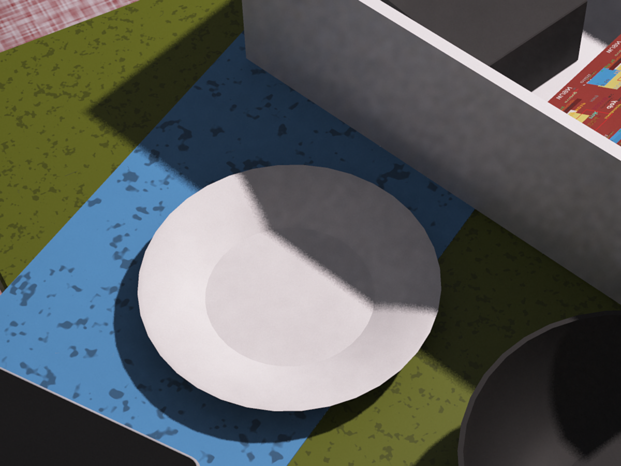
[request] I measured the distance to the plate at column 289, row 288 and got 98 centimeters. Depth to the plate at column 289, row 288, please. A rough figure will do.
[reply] I'll go with the given 98 centimeters.
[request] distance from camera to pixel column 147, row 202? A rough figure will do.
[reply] The camera is 103 centimeters from pixel column 147, row 202.
